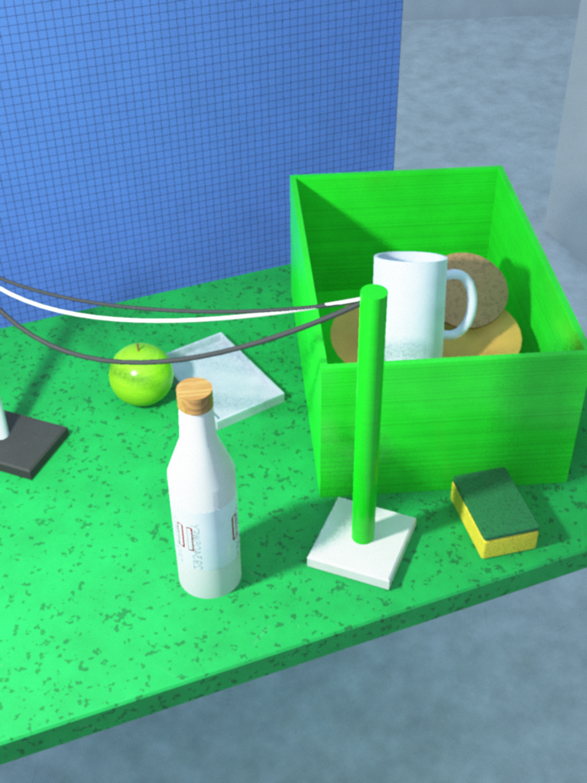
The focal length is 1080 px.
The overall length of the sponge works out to 9.2 centimetres.
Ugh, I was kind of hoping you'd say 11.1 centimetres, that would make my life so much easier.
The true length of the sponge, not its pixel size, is 9.2 centimetres.
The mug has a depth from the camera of 108.4 centimetres.
